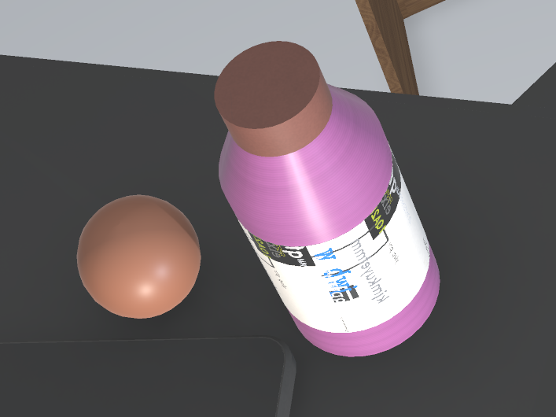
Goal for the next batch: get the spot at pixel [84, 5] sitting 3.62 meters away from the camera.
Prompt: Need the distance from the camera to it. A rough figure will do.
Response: 2.69 meters

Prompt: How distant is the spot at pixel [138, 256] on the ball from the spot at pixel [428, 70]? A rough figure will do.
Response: 1.9 meters

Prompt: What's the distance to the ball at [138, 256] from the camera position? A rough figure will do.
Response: 0.56 meters

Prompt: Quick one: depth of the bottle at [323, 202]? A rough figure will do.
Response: 0.49 meters

